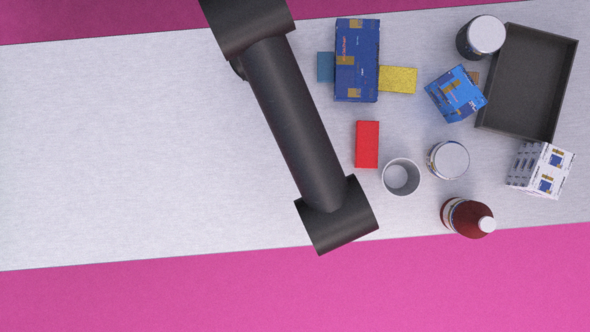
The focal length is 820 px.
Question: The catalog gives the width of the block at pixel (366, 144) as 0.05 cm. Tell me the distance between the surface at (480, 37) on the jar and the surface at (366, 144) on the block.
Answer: 0.33m

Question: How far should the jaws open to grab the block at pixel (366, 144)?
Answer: 0.05 cm can't be right. It looks like about 0.05m.

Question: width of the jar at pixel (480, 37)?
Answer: 0.08m

